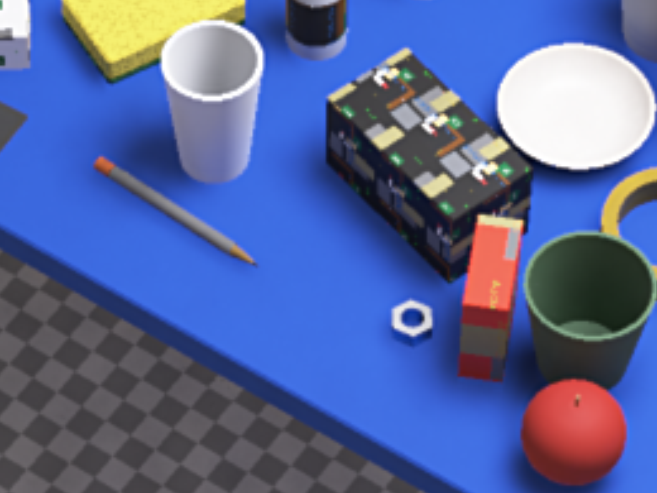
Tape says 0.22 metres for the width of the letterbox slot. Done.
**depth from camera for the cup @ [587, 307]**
2.5 metres

